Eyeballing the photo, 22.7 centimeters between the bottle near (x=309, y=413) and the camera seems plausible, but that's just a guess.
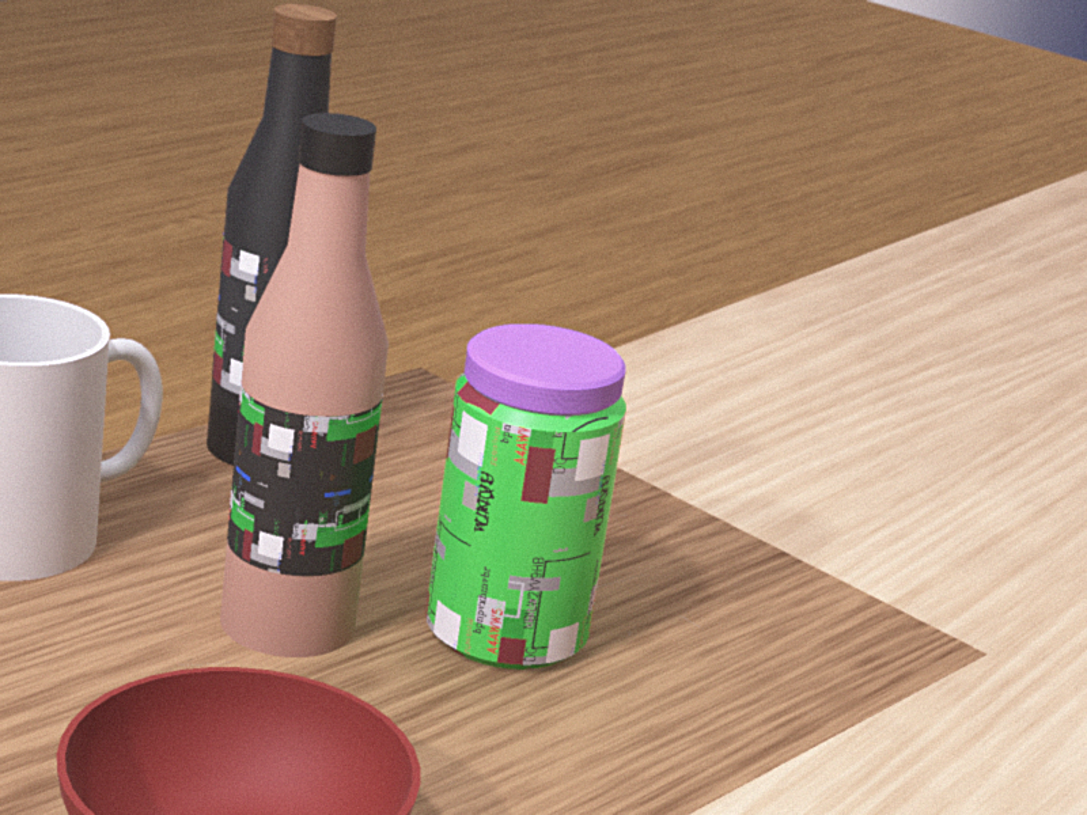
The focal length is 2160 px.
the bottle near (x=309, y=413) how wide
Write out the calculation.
Distance from the camera ≈ 90.0 cm
Endpoints: (242, 377), (382, 393)
Size in the image = sqrt((382 - 242)^2 + (393 - 377)^2) = 141 px
Physical size = distance from the camera * size in the image / focal length = 90.0 * 141 / 2160 = 5.9 cm
